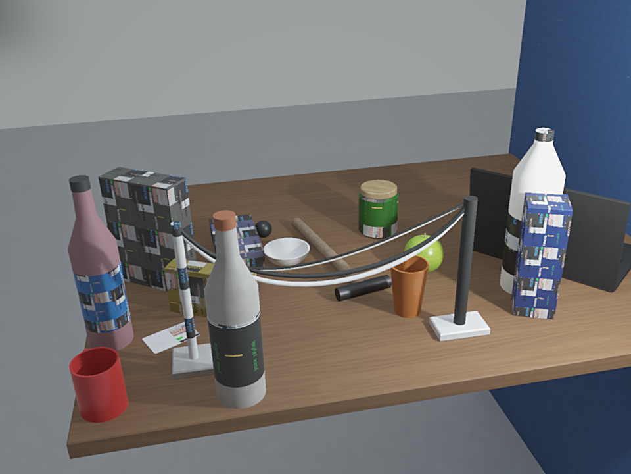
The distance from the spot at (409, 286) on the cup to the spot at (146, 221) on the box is 50 centimeters.
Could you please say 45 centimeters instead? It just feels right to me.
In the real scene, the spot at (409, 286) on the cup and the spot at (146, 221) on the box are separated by 50 centimeters, point to point.
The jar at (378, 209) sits 141 centimeters from the camera.
